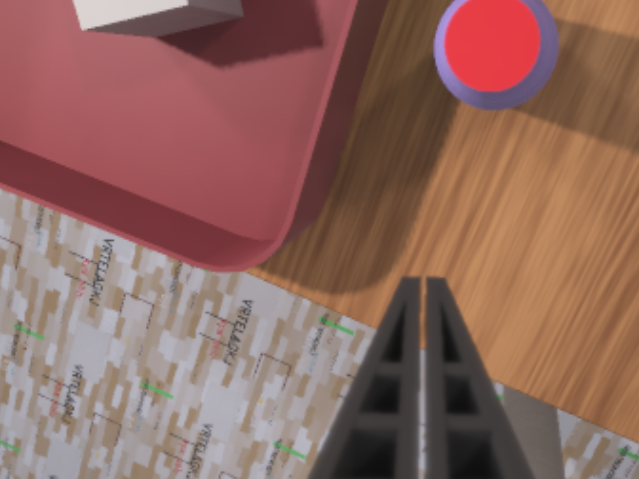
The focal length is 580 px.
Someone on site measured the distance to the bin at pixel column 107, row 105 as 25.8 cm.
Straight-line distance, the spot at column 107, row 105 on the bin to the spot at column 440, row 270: 15.4 cm.
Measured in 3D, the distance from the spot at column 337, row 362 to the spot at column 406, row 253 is 69 cm.
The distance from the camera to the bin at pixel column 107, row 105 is 25.8 cm.
